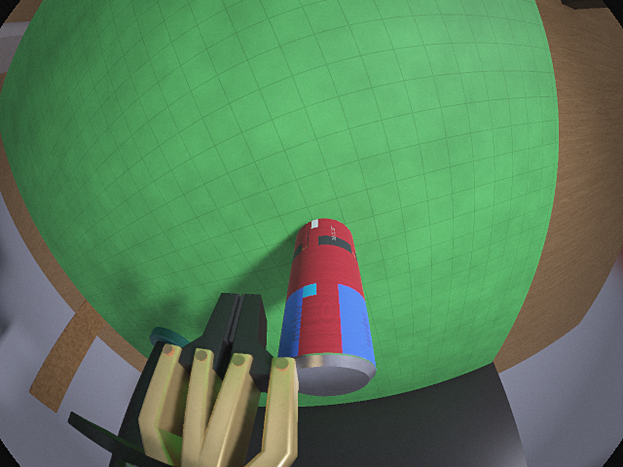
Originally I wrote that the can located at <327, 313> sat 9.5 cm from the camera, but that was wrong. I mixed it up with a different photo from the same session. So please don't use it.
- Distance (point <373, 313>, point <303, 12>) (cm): 31.6
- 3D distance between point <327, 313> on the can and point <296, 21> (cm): 19.4
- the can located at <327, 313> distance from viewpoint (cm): 11.2
